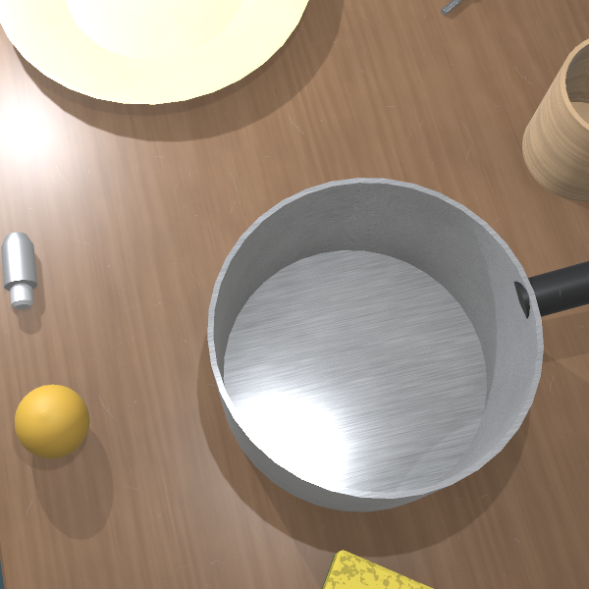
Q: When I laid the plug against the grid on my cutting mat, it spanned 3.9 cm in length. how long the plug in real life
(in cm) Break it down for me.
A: Actual size = 3.9 cm (from the question)
There's nothing to calculate: the length is 3.9 cm.
